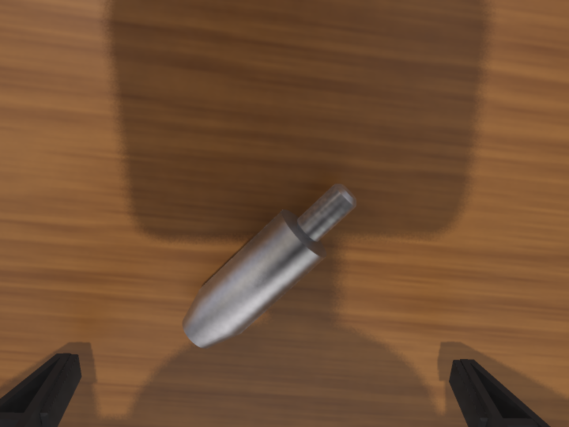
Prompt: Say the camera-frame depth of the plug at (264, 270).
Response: About 9.4 cm from the camera.

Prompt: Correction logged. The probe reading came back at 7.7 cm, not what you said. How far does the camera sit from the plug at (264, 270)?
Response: No need to estimate: it's 7.7 cm.

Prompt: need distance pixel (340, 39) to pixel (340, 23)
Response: 0.2 cm

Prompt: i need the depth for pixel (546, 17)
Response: 7.4 cm.

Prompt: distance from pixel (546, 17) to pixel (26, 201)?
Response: 7.9 cm

